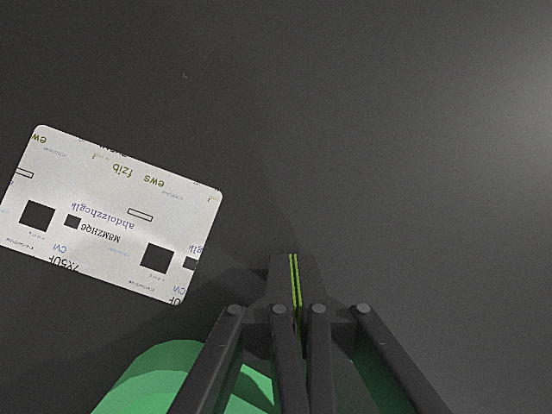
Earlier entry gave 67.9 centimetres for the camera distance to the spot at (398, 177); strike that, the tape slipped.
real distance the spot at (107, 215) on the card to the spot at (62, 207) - 1.9 centimetres
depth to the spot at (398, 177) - 17 centimetres
